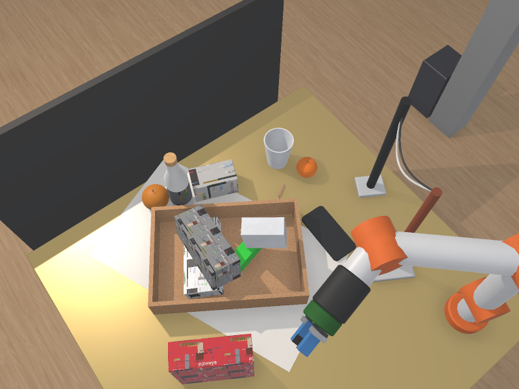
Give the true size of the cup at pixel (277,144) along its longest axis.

0.12 metres.

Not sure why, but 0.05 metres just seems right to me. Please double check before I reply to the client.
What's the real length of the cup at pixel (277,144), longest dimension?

0.12 metres.

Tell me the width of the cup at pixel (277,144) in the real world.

0.07 metres.

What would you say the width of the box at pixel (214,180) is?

0.12 metres.

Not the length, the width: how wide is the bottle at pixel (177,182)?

0.06 metres.

